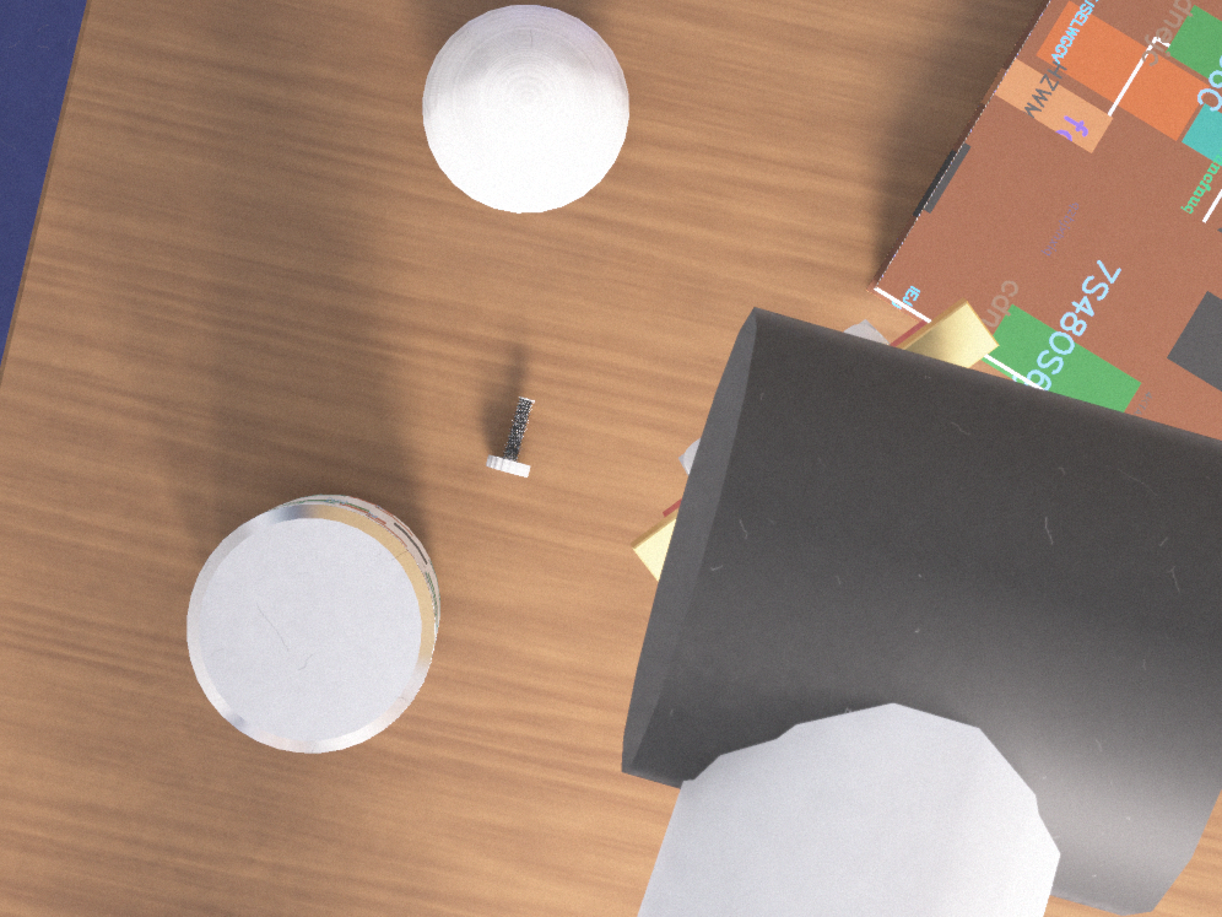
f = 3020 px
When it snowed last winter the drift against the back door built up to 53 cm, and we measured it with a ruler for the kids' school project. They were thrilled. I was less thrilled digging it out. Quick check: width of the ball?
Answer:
6.5 cm.
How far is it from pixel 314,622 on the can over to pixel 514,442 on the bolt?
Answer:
12.9 cm.
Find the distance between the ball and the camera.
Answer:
93.9 cm.
